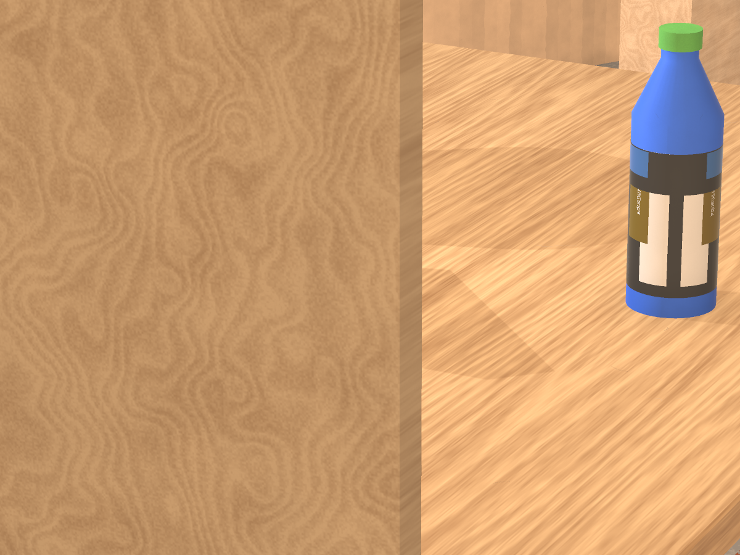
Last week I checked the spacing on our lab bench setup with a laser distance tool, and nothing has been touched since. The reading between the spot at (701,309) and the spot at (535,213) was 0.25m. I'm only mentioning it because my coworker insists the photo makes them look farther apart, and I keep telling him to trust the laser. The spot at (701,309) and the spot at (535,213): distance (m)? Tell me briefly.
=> A string stretched from the spot at (701,309) to the spot at (535,213) would measure 0.25m.
